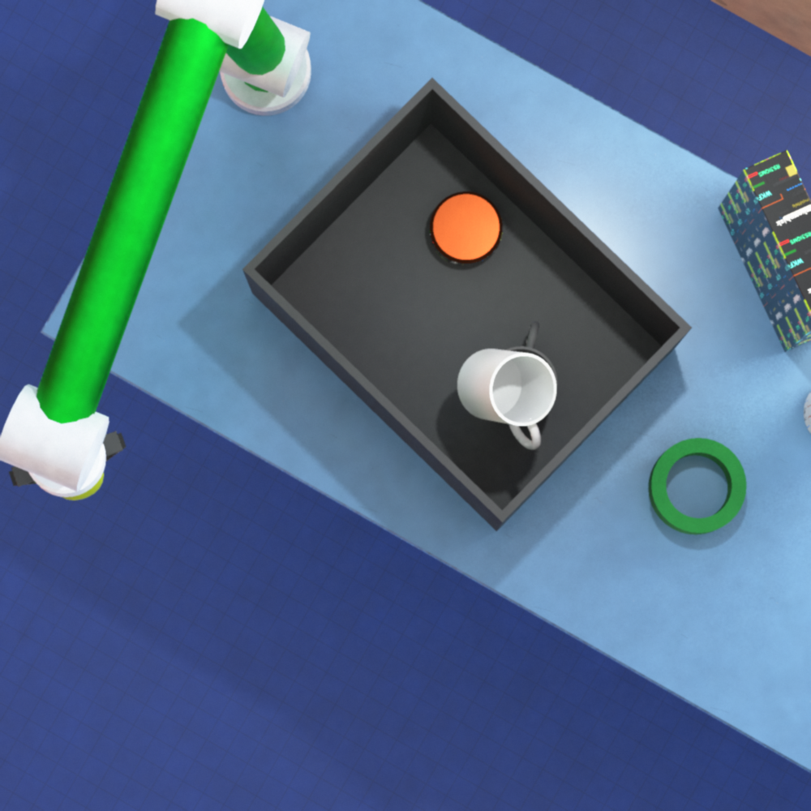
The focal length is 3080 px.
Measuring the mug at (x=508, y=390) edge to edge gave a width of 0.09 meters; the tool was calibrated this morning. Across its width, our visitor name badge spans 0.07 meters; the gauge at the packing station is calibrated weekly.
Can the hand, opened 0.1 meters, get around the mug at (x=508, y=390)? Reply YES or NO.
YES
